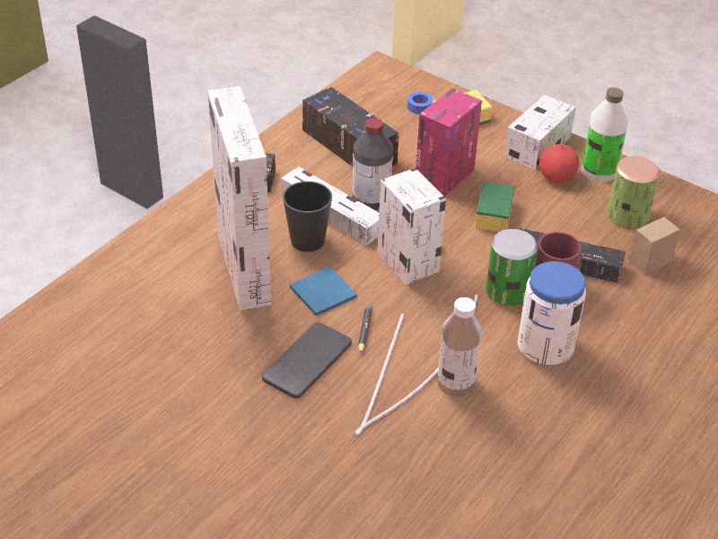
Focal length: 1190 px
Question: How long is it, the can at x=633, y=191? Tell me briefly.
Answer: About 0.13 m, I think.

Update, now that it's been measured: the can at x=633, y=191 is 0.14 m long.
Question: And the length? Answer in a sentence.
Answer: It's 0.14 m, as stated.

